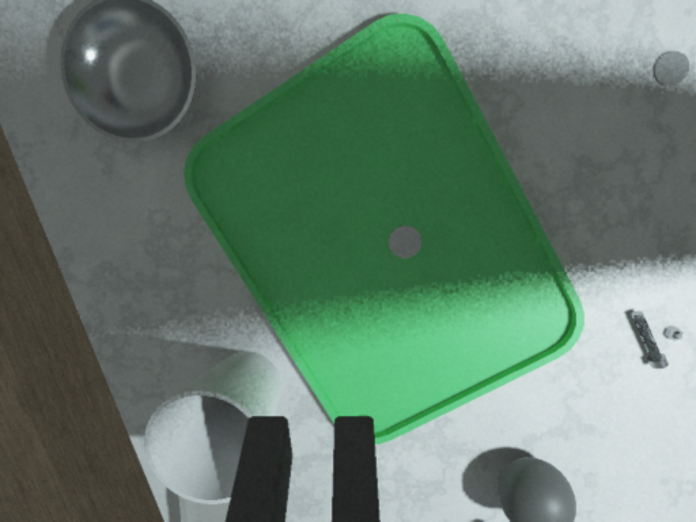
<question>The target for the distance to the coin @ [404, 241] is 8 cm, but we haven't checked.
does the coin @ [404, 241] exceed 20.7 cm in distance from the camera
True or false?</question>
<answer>true</answer>
